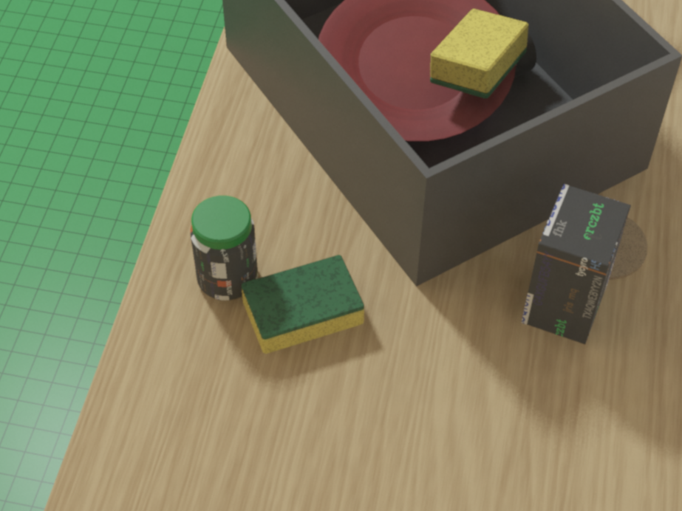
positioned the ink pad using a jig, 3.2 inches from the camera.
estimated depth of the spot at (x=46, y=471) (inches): 83.1
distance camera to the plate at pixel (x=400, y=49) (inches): 54.8
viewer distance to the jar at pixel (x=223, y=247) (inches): 47.5
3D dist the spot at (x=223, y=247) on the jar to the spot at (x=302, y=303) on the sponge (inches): 3.8
